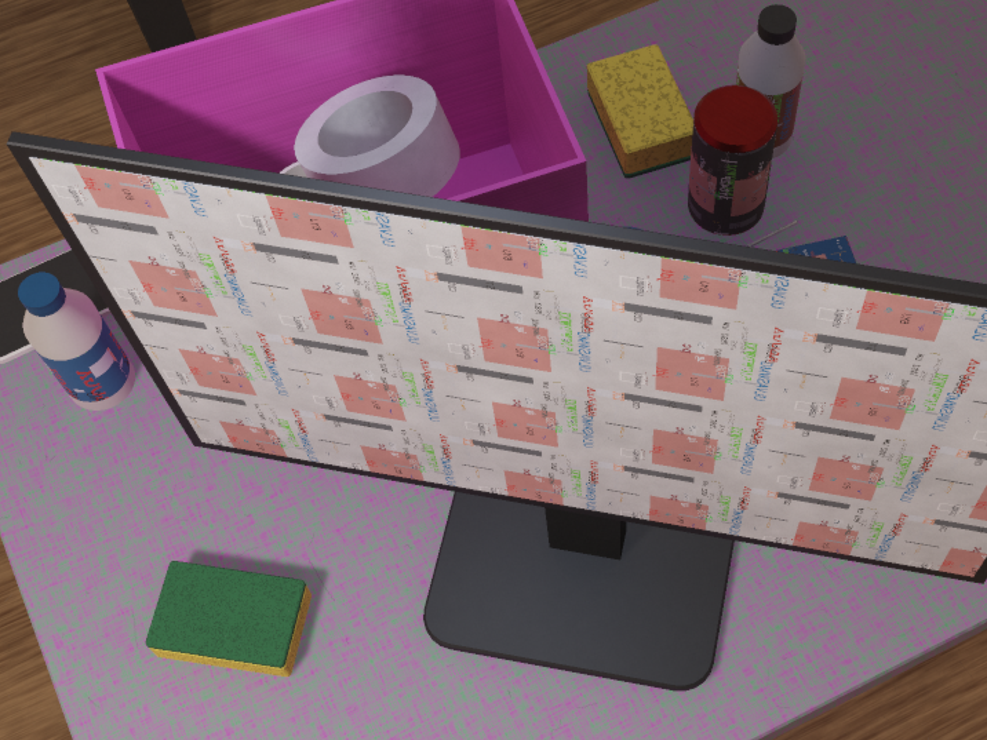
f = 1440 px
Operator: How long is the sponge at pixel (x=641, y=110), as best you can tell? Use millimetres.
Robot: 110 mm
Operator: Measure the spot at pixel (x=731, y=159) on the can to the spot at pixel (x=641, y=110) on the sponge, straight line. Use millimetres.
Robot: 143 mm
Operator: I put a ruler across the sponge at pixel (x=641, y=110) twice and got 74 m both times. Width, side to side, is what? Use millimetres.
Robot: That 74 m doesn't fit this picture. I'd estimate 74 mm.
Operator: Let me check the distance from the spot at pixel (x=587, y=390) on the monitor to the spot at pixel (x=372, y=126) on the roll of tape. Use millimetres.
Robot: 399 mm
